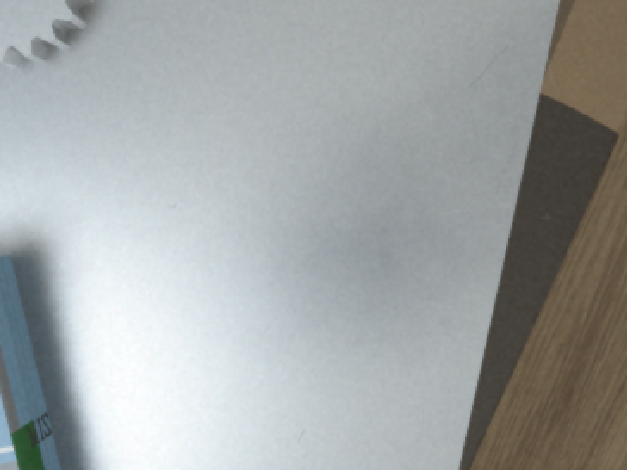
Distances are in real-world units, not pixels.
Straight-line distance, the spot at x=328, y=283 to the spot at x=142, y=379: 2.8 inches.
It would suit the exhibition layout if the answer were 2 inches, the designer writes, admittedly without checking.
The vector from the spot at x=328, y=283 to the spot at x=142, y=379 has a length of 2.8 inches.
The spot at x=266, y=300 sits 9.7 inches from the camera.
